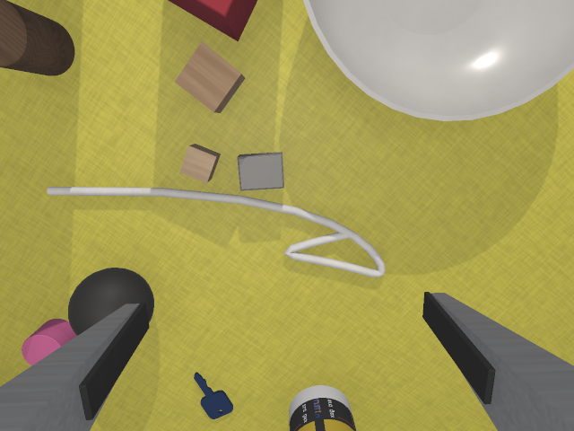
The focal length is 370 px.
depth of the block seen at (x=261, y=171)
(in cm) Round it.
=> about 25 cm
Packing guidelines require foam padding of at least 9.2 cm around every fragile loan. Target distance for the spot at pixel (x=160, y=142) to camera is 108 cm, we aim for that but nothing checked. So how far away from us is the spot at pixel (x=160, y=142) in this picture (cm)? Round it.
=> about 27 cm
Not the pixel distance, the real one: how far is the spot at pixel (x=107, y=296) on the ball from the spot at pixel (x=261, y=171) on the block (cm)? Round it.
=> about 13 cm
